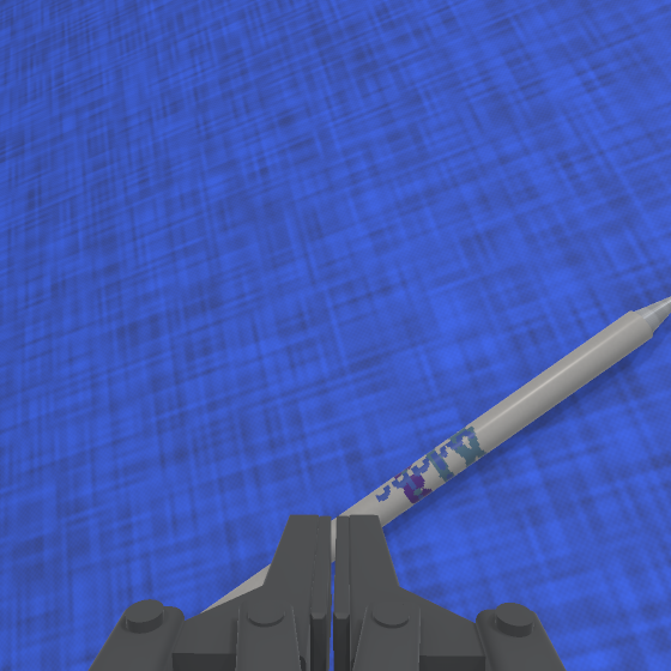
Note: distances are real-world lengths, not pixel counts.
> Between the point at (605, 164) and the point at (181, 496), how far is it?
13.8 cm
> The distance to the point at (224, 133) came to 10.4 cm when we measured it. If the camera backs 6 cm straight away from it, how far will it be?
16.4 cm
